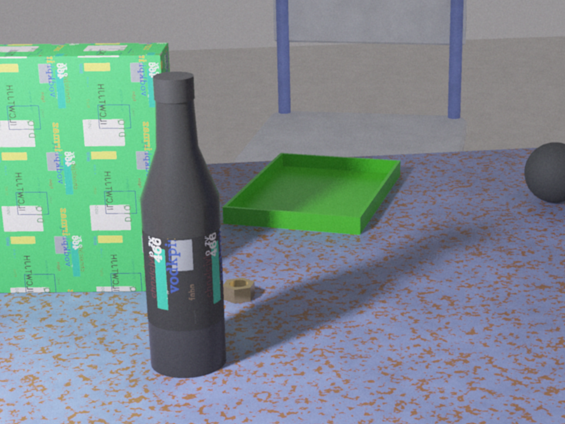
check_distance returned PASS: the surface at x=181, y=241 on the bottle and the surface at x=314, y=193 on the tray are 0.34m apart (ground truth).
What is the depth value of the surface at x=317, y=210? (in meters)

~0.92m.

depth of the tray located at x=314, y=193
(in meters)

~0.96m.

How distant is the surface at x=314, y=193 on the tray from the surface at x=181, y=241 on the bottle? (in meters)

0.34m.

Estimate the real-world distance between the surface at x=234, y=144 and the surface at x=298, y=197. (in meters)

~2.03m.

